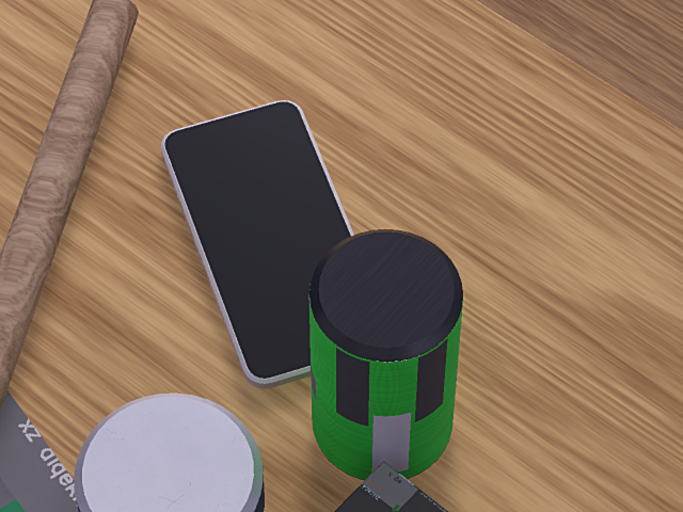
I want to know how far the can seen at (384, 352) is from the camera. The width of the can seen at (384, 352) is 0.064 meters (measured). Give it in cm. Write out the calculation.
Physical size ≈ 6.4 cm (as stated)
Endpoints: (311, 354), (458, 354)
Apparent size = 458 − 311 = 147 px
Focal length ≈ 2400 px
Distance from the camera = focal length × physical size / apparent size = 2400 × 6.4 / 147 = 104.5 cm
